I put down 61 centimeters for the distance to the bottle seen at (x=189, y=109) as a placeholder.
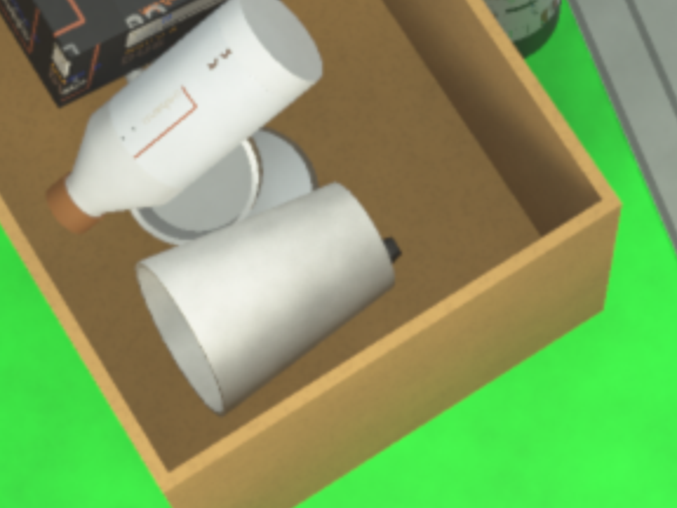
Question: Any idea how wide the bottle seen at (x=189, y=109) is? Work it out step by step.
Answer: Distance ≈ 141.4 cm
Edges: (141, 76), (213, 163)
Apparent size = √((213 - 141)² + (163 - 76)²) = 113 px
Focal length ≈ 2830 px
True size = distance · apparent size / focal length = 141.4 · 113 / 2830 = 5.6 cm
